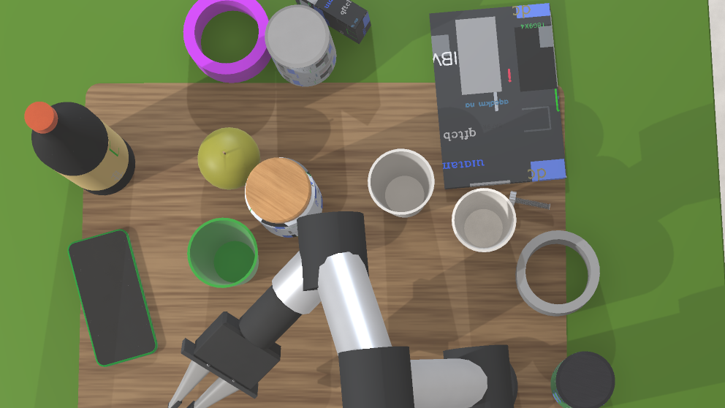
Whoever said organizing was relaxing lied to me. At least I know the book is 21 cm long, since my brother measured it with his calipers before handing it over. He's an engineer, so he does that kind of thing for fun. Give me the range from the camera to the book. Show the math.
Physical span = 21.0 cm (your figure)
Edges: (490, 8), (505, 183)
Span in pixels = √((505 − 490)² + (183 − 8)²) = 176 px
Focal length ≈ 1660 px
Depth = focal length × physical span ÷ span in pixels = 1660 × 21.0 ÷ 176 = 198.1 cm
